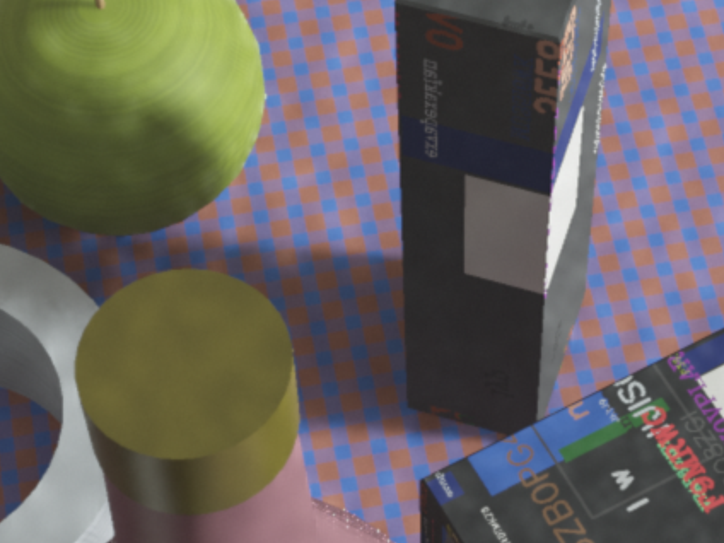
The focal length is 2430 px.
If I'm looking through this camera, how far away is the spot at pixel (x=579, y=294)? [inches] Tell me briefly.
Somewhere near 26.5 inches.

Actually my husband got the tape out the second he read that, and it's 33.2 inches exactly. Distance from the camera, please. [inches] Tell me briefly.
33.2 inches, as you mentioned.

